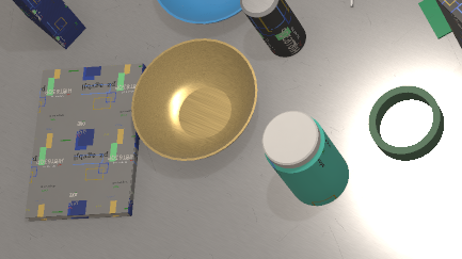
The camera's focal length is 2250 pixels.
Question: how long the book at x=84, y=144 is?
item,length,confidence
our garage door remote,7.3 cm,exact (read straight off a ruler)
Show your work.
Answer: Depth ≈ 302.5 cm
Endpoints: (78, 217), (93, 67)
Span in the image = sqrt((93 - 78)^2 + (217 - 67)^2) = 151 px
Actual span = depth * span in the image / focal length = 302.5 * 151 / 2250 = 20.3 cm
